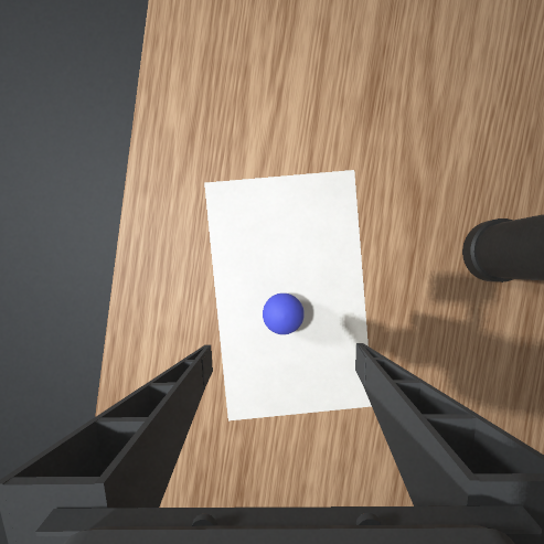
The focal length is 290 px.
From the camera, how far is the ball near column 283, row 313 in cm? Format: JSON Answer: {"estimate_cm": 37}
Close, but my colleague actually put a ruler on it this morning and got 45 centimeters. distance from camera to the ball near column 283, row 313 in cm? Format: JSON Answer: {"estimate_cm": 45}
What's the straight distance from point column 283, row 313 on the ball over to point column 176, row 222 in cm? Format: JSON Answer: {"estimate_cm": 25}
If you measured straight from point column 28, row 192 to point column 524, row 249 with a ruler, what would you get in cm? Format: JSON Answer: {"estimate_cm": 198}
